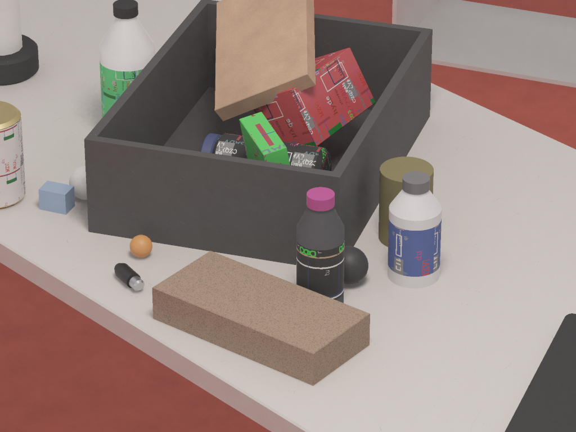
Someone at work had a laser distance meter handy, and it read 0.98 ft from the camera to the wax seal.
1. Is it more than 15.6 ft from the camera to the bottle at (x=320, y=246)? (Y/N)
N
